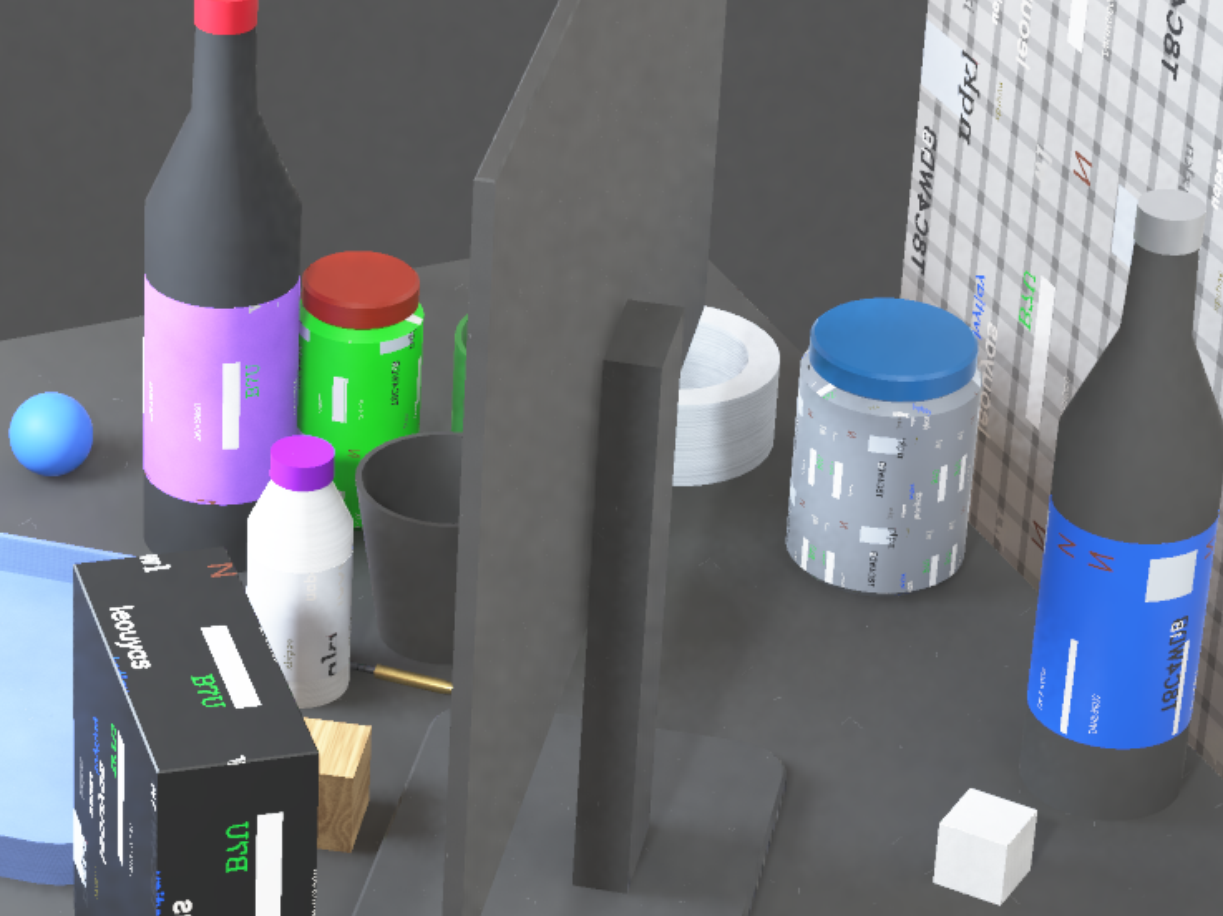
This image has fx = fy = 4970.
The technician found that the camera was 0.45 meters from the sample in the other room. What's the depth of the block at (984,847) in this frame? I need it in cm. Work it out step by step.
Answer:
Physical span ~ 4.3 cm
Endpoints: (939, 831), (1029, 861)
Span in the image = sqrt((1029 - 939)**2 + (861 - 831)**2) = 95 px
Depth = focal length * physical span / span in the image = 4970 * 4.3 / 95 = 225.0 cm
